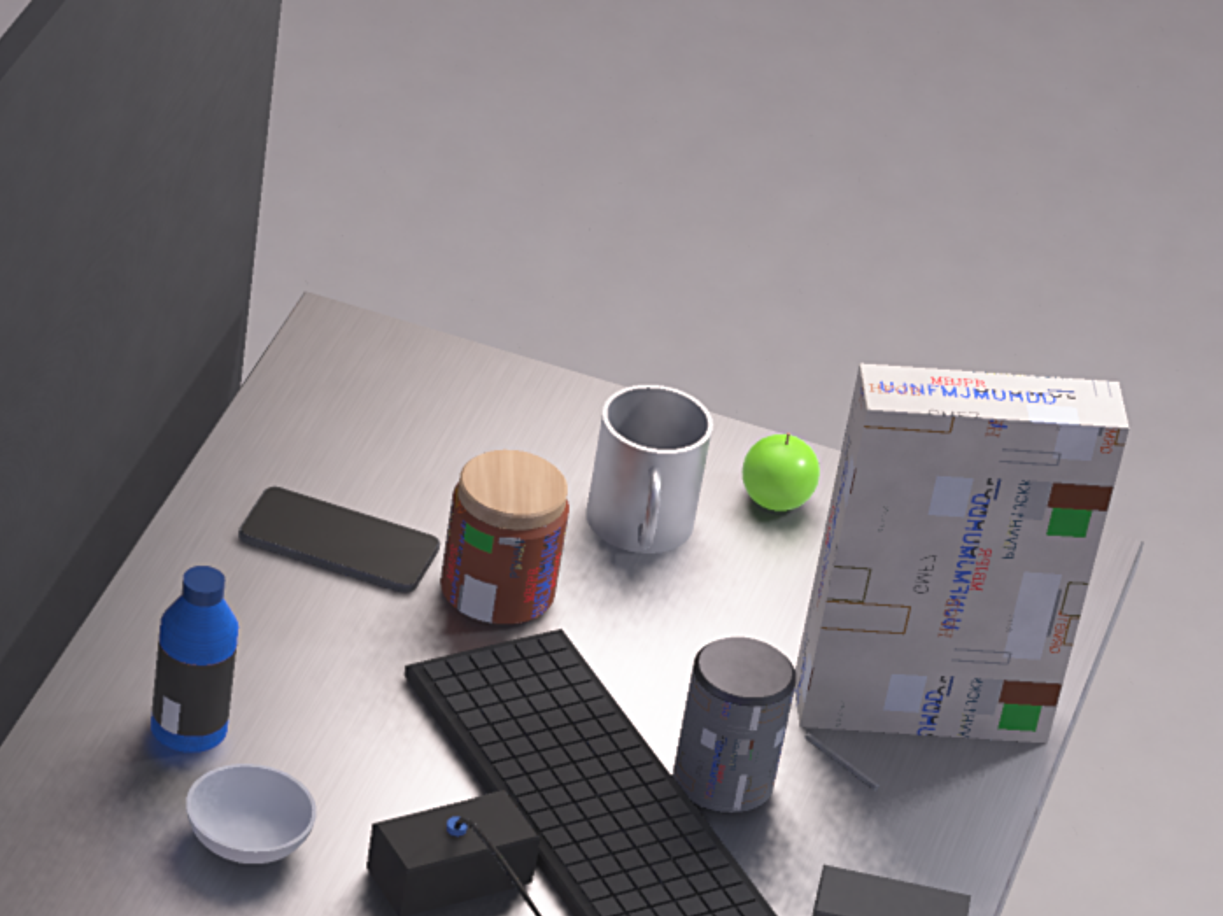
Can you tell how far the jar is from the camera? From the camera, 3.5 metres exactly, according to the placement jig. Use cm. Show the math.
Distance ≈ 350.0 cm (your figure)
So the depth is 350.0 cm.
